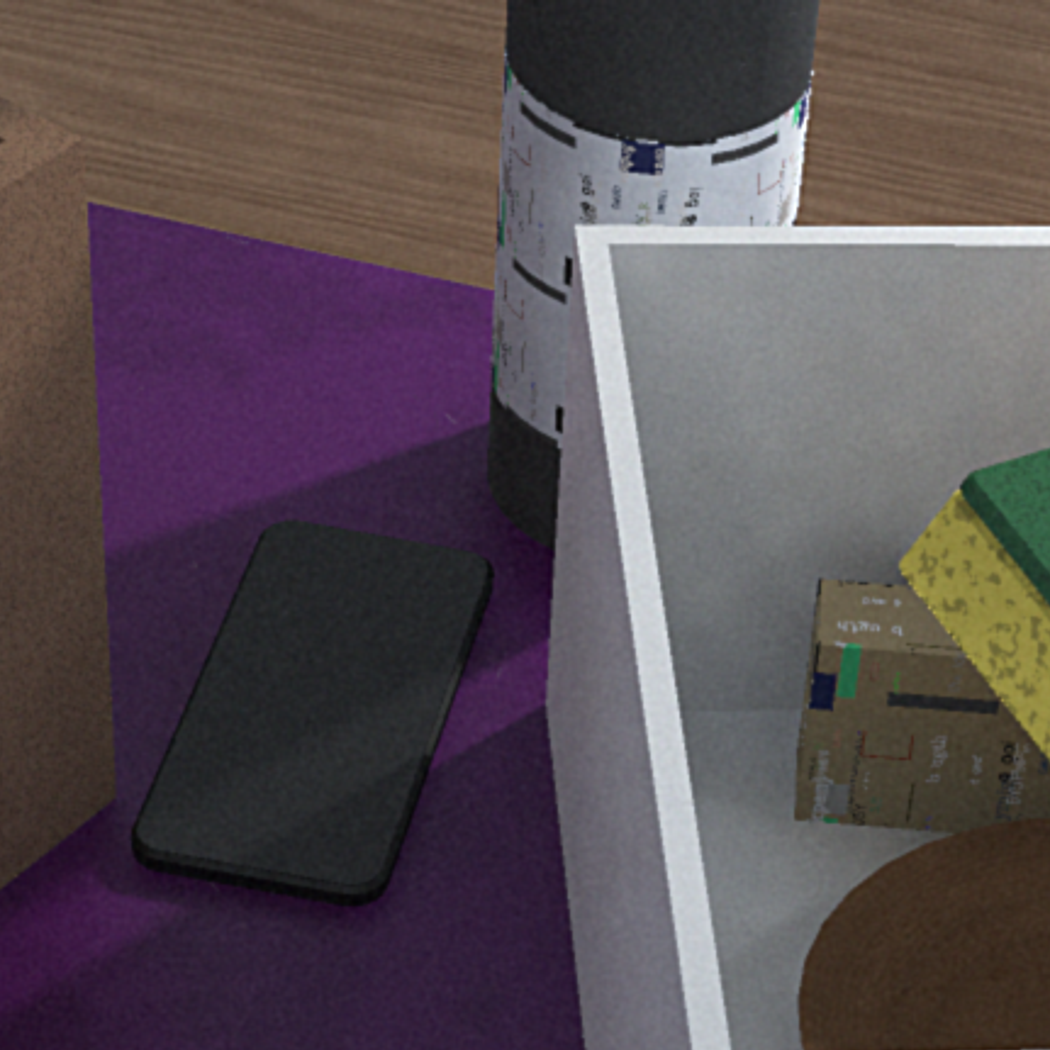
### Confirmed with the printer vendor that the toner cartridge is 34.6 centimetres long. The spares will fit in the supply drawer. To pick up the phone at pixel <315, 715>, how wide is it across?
7.4 centimetres

